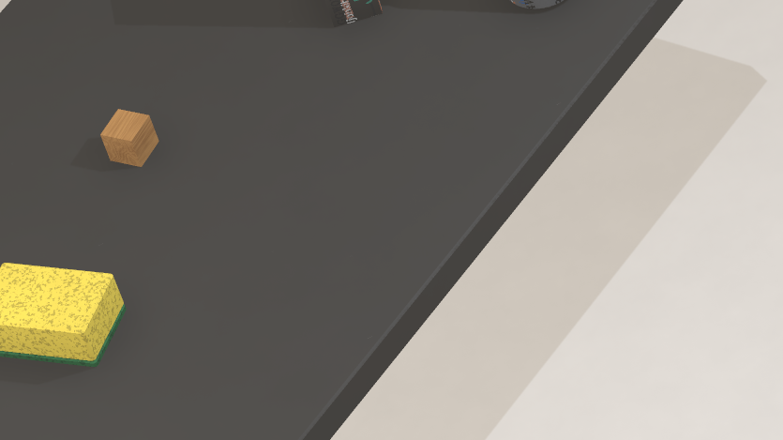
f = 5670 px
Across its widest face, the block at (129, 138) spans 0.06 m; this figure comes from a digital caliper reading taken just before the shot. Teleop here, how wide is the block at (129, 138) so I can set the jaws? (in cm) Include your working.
Actual size ≈ 6.0 cm, as given
So the width is 6.0 cm.
